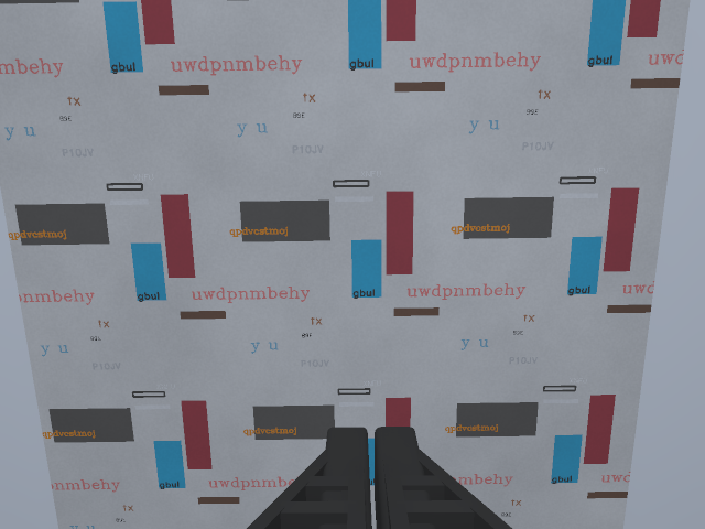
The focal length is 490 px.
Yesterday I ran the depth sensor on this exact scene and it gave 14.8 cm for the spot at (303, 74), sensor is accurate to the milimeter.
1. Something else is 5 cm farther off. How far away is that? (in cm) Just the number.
19.8
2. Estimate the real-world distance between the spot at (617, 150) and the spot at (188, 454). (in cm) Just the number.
17.6
